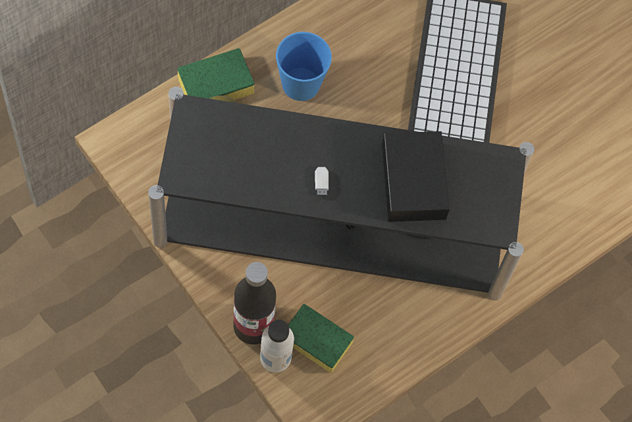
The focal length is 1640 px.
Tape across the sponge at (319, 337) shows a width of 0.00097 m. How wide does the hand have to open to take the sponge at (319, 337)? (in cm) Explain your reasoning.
0.00097 m can't be right, so I'll go by the picture.
Distance ≈ 243.6 cm
Edges: (305, 355), (329, 319)
Size in the image = √((329 − 305)² + (355 − 319)²) = 43 px
Physical size = distance × size in the image ÷ focal length = 243.6 × 43 ÷ 1640 = 6.4 cm
